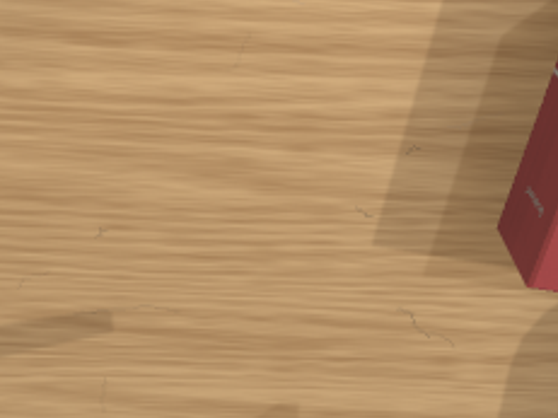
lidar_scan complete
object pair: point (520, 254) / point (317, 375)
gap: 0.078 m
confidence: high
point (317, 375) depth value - 0.267 m
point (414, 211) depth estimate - 0.24 m
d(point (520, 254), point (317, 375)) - 0.078 m
